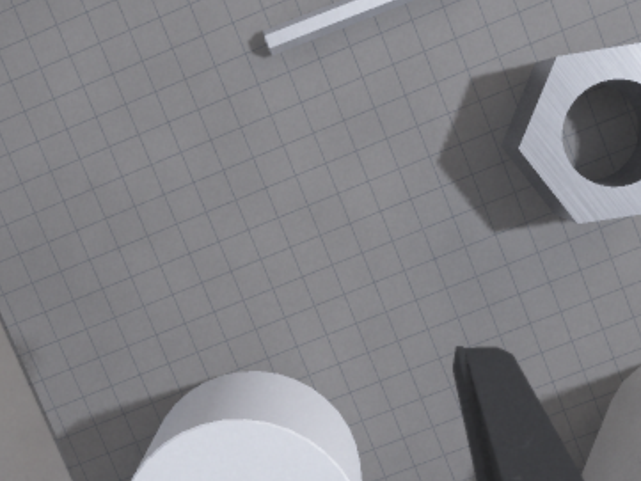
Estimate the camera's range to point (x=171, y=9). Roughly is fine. 21 centimetres
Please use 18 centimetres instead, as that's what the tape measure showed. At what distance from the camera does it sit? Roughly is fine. 18 centimetres
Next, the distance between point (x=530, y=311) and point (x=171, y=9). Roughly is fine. 10 centimetres
